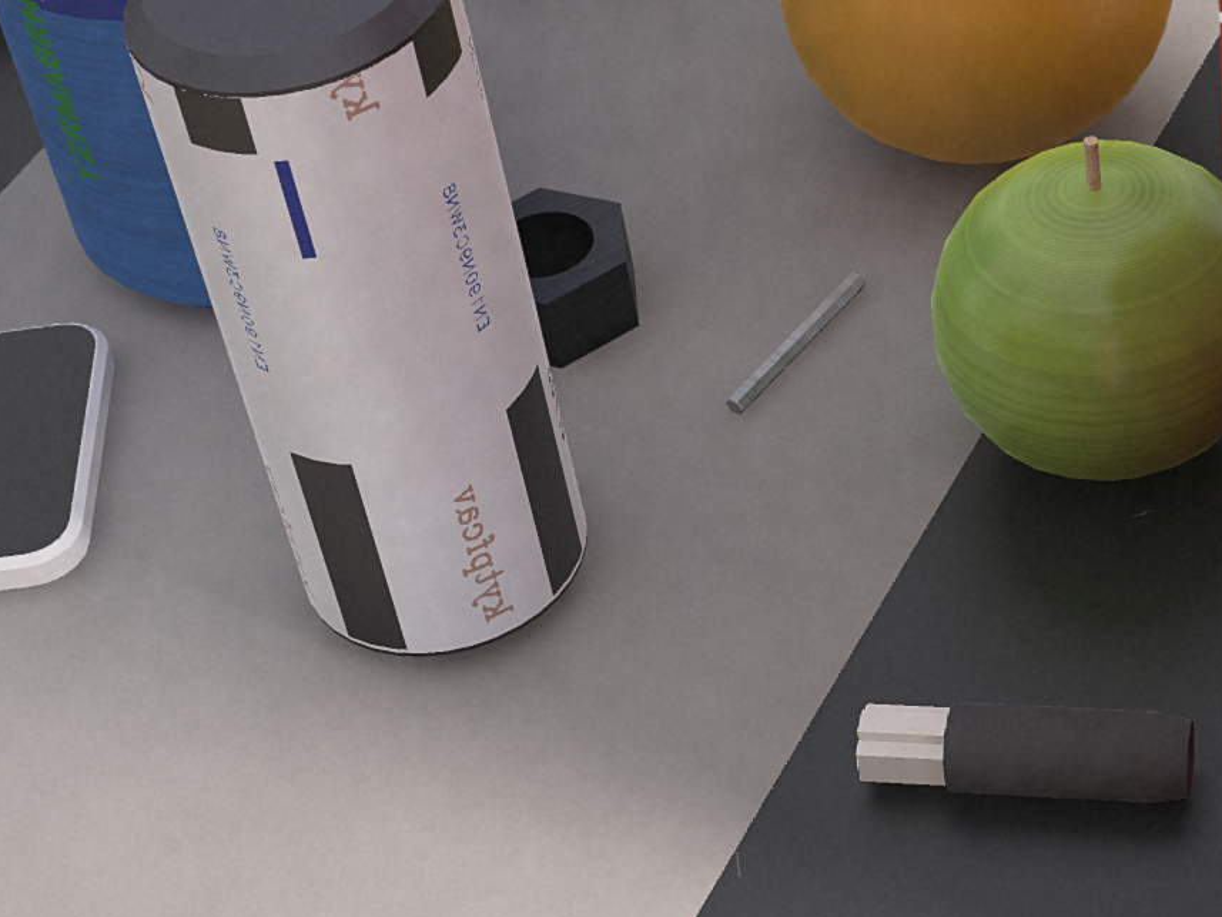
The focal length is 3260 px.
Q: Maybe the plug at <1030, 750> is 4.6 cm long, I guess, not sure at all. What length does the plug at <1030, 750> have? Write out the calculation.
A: Distance: about 54.1 cm
Opposite edges: (859, 743), (1192, 758)
Apparent size = sqrt((1192 - 859)^2 + (758 - 743)^2) = 333 px
Actual size = distance * apparent size / focal length = 54.1 * 333 / 3260 = 5.5 cm
